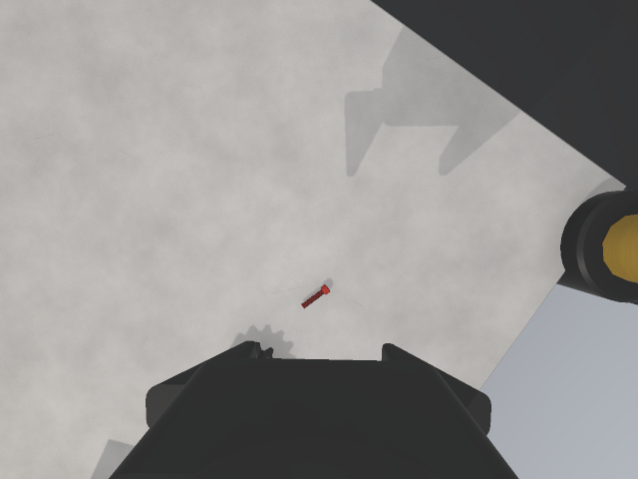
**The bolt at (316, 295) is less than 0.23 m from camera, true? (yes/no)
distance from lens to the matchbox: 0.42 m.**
No.

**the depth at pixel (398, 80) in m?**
0.26 m.

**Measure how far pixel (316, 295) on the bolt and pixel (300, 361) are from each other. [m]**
0.17 m.

